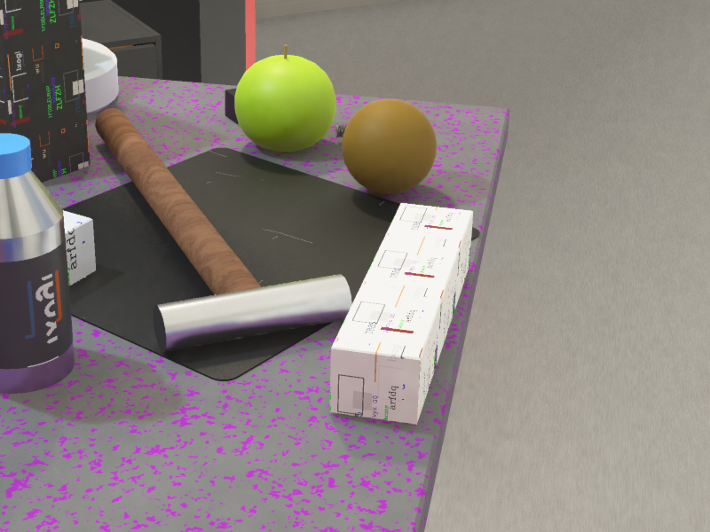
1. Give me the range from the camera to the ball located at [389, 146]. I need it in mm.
922 millimetres
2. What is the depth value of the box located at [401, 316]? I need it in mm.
718 millimetres
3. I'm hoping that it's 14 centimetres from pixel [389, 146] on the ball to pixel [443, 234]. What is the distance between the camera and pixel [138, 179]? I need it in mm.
933 millimetres
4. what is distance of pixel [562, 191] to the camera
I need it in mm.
3007 millimetres
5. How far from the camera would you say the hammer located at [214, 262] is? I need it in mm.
806 millimetres
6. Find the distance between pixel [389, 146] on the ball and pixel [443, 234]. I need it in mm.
131 millimetres
